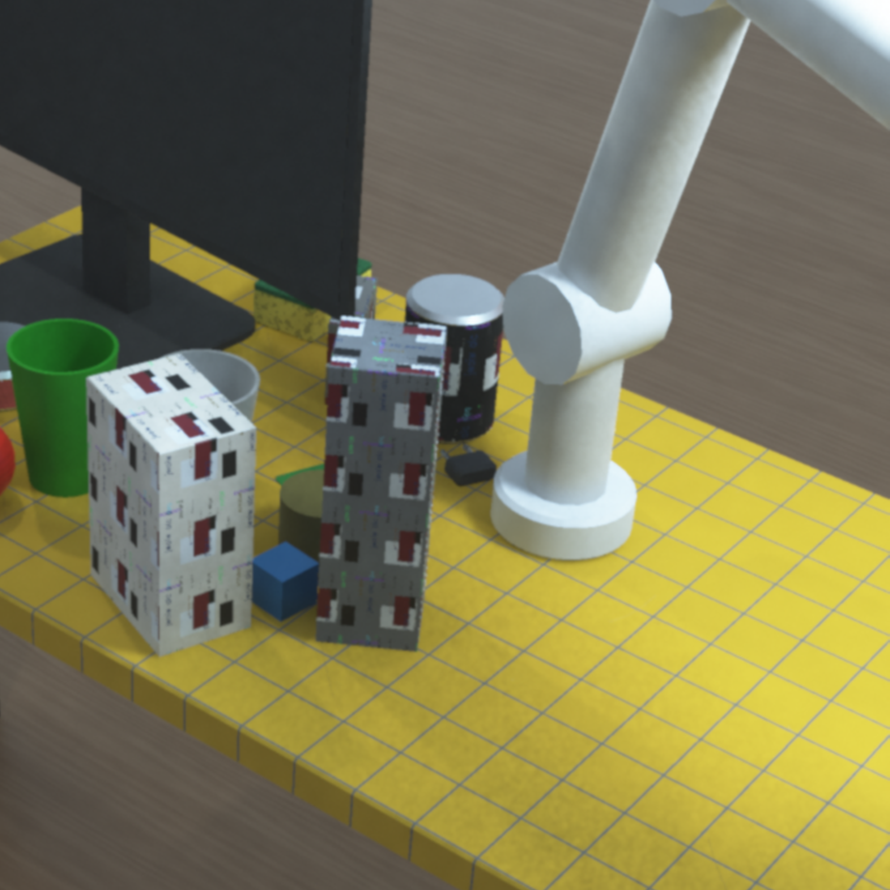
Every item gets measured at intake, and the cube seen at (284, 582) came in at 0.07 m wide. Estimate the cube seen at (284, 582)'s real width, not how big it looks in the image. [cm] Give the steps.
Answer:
Actual size ≈ 7.0 cm, as given
Answer: 7.0 cm
